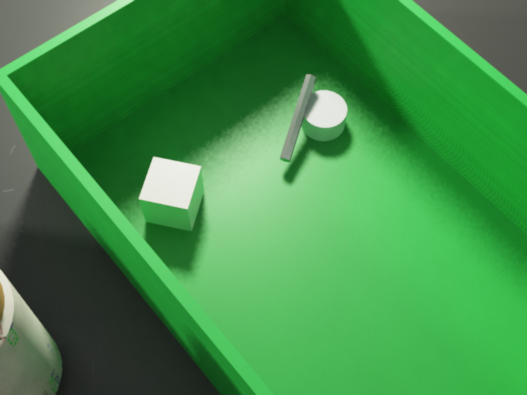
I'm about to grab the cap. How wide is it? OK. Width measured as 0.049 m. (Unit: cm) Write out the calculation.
Physical size = 4.9 cm (your figure)
So the width is 4.9 cm.
